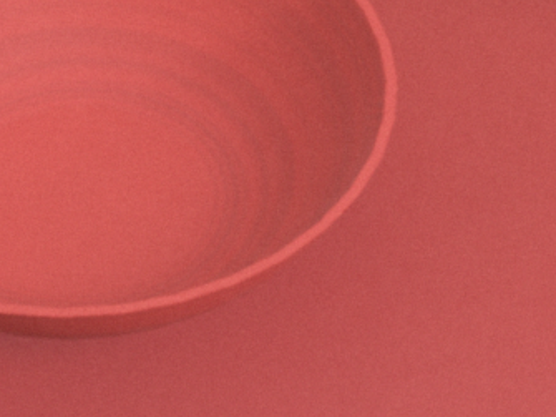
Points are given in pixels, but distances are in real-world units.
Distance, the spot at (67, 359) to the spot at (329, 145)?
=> 0.1 m
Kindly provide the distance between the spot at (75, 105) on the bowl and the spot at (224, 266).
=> 0.086 m
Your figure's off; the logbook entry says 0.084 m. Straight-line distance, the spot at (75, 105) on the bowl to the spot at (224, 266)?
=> 0.084 m
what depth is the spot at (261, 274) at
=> 0.683 m
